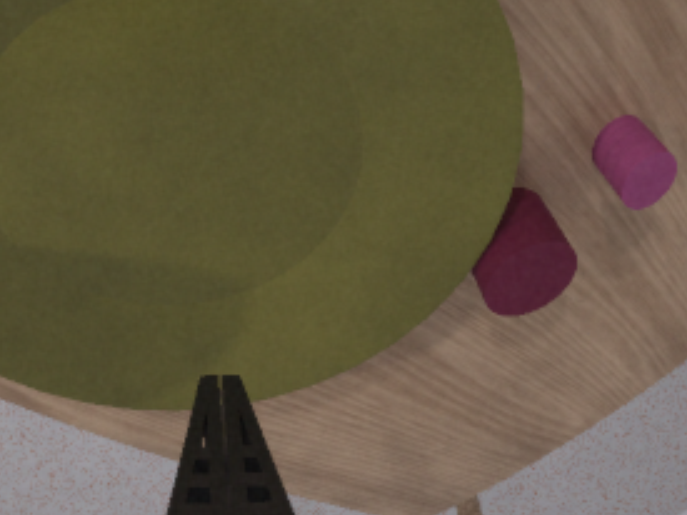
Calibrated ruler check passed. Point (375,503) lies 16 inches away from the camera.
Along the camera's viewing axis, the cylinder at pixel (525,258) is 8.3 inches out.
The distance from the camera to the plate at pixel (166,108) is 6.7 inches.
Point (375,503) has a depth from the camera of 16 inches.
